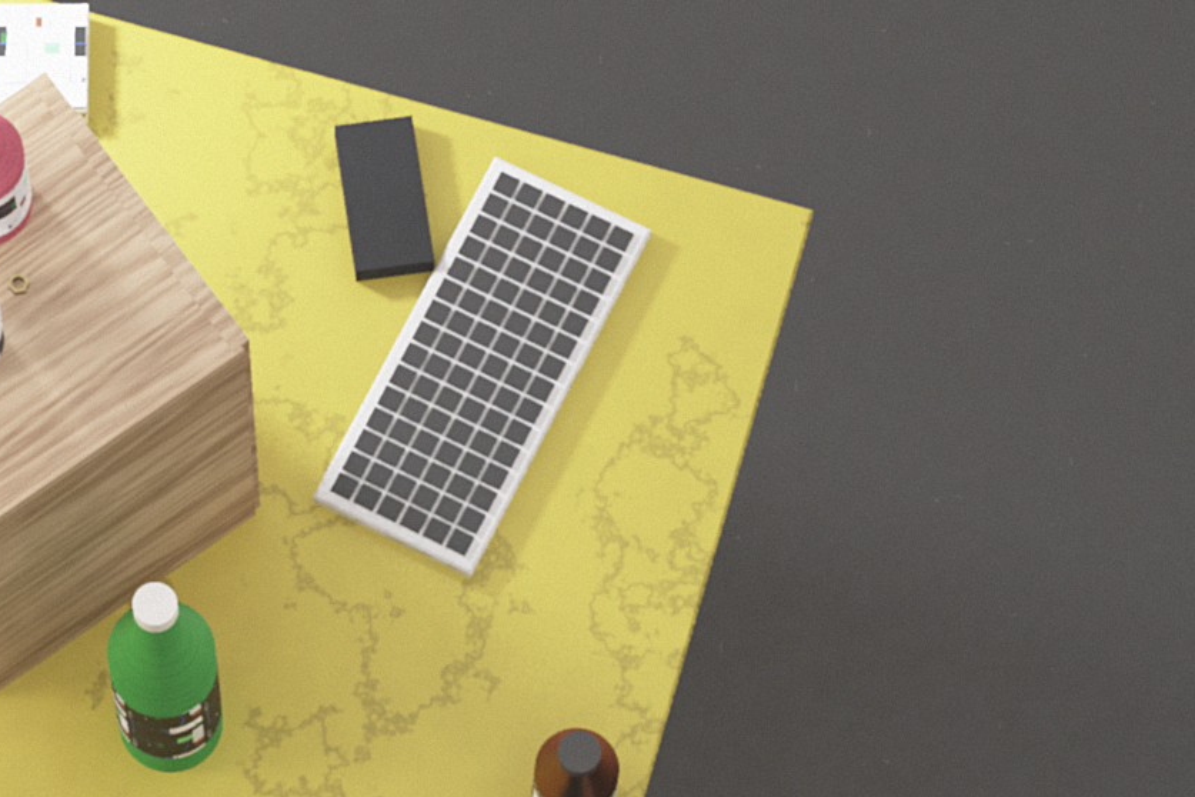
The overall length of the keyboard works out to 0.3 metres.
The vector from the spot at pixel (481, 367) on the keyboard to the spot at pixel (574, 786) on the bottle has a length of 0.37 metres.
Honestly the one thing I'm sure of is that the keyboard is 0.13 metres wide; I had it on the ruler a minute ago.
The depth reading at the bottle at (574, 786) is 3.73 metres.
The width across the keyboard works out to 0.13 metres.
